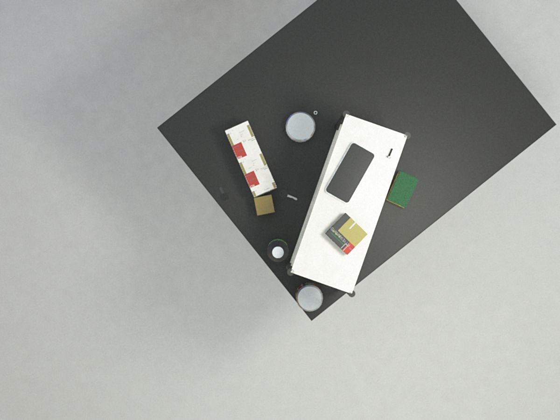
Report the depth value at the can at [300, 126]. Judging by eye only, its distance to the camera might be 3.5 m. Roughly 2.4 m.
